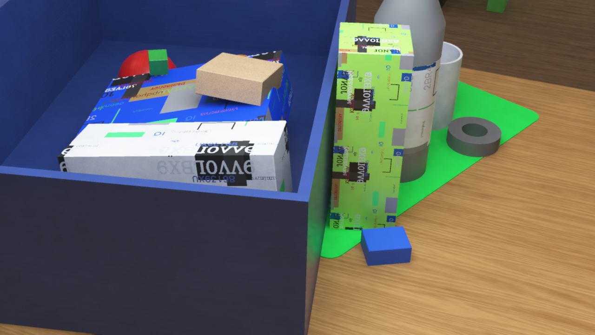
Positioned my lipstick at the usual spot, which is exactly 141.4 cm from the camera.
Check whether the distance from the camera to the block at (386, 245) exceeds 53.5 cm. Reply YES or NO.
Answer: YES
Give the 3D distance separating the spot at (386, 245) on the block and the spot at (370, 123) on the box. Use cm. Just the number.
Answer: 12.4
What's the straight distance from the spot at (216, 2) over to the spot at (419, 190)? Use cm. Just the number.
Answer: 45.2
